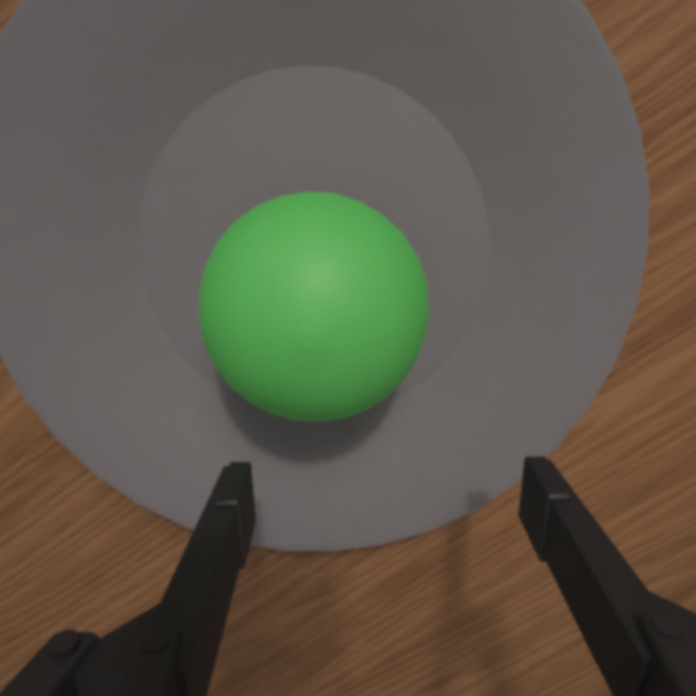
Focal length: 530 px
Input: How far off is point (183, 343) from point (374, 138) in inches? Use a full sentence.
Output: The segment joining point (374, 138) and point (183, 343) has a length of 3.9 in.
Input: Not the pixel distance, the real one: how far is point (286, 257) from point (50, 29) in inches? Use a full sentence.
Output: Taking depth into account, point (286, 257) and point (50, 29) are 3.9 in apart.
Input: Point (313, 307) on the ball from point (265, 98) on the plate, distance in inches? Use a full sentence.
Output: The vector from point (313, 307) on the ball to point (265, 98) on the plate has a length of 3.4 in.
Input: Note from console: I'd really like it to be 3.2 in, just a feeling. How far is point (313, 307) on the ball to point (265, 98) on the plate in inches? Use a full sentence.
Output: The segment joining point (313, 307) on the ball and point (265, 98) on the plate has a length of 3.4 in.
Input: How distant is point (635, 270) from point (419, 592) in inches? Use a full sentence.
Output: Measured point to point, point (419, 592) and point (635, 270) are 6.3 in apart.
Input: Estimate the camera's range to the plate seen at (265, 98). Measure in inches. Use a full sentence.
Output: The distance between the lens and the plate seen at (265, 98) is 6.7 in.
